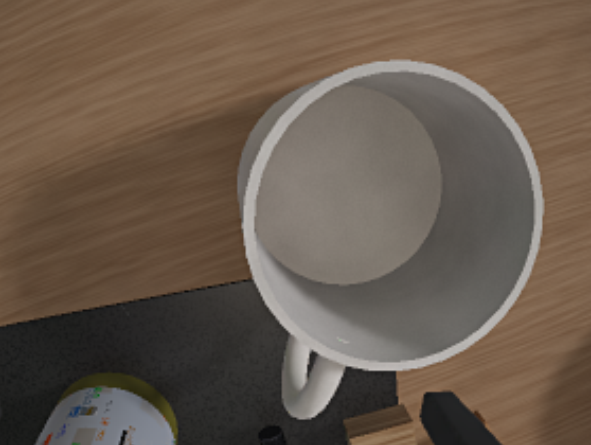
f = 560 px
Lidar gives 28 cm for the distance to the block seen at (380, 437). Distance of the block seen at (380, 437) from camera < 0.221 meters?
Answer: no
